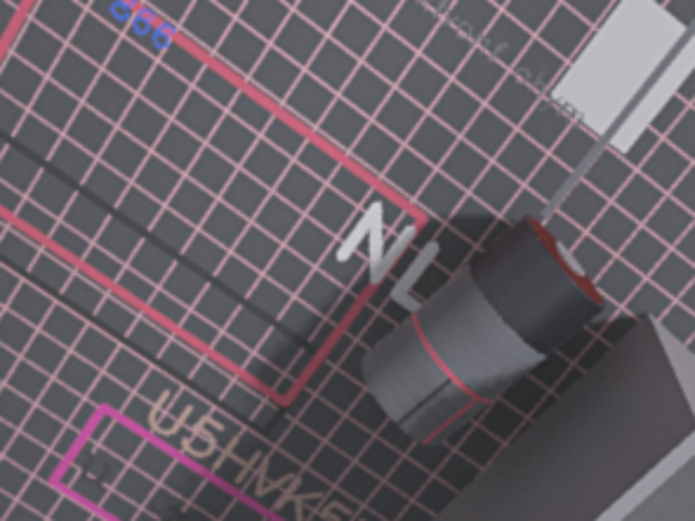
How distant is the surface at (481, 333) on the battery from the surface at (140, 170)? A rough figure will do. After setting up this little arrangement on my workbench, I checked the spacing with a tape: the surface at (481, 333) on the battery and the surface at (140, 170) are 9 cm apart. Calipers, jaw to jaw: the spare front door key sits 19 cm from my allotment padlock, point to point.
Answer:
9 cm, going by the figure you gave.
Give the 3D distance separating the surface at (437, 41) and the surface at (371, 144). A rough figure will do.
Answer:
3 cm
